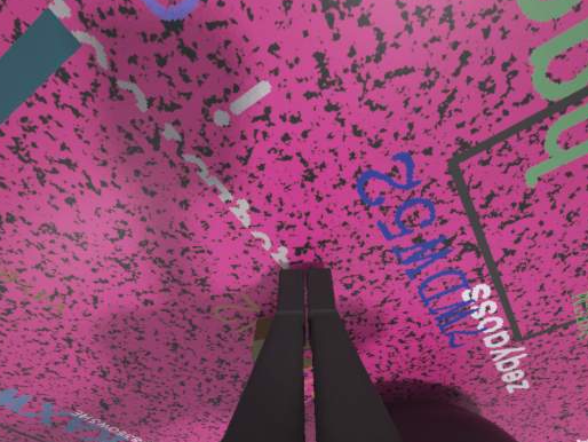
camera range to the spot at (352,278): 112 mm
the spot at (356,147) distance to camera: 87 mm
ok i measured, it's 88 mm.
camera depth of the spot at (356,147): 88 mm
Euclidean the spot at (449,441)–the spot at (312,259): 88 mm
